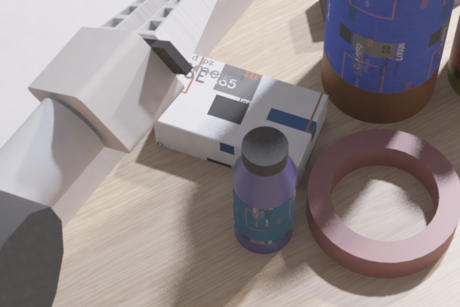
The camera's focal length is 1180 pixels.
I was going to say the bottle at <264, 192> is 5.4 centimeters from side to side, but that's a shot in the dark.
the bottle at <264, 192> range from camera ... 76.2 centimeters
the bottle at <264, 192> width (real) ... 4.1 centimeters
